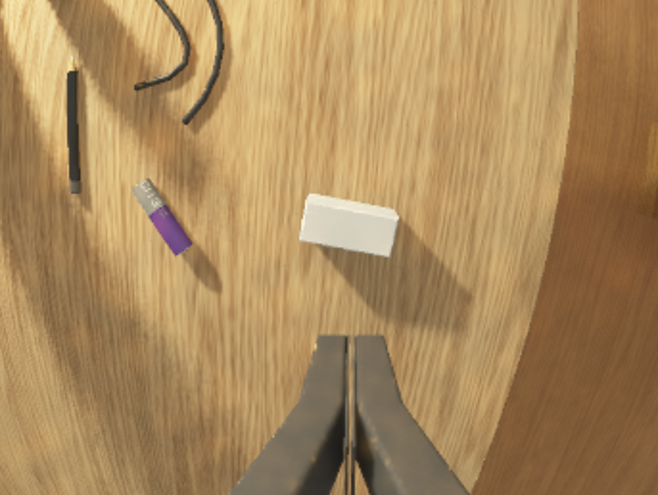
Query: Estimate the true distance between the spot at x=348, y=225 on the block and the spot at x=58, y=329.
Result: 31.5 centimetres
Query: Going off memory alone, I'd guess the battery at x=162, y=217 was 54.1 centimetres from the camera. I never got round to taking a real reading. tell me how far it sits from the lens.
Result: 31.8 centimetres
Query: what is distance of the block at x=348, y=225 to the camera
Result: 29.8 centimetres
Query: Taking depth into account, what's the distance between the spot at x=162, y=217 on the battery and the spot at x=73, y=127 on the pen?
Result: 11.6 centimetres
